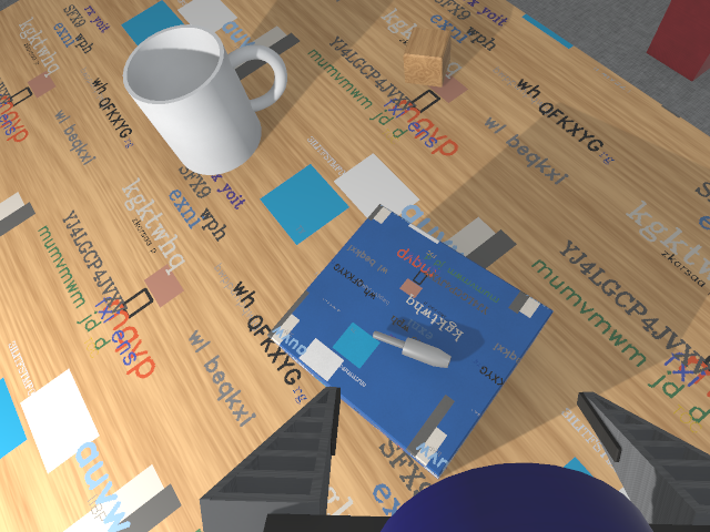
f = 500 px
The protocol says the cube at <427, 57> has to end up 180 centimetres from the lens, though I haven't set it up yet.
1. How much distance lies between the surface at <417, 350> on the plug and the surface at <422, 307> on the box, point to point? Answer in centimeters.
2.8
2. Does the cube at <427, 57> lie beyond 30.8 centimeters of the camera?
Yes.
